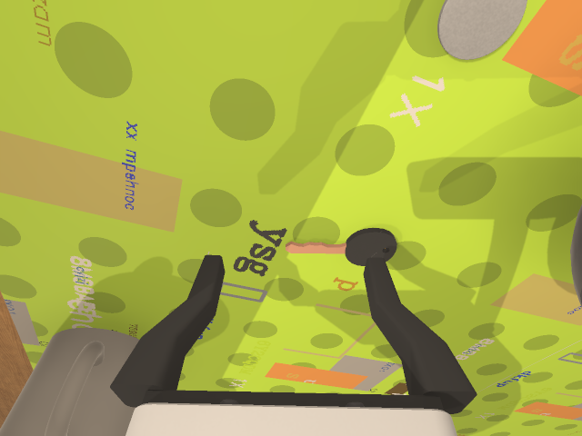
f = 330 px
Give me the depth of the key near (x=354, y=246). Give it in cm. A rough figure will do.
17
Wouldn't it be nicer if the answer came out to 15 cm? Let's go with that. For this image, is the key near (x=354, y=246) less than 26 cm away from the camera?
Yes
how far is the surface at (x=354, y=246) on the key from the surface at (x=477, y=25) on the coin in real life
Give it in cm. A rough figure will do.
10
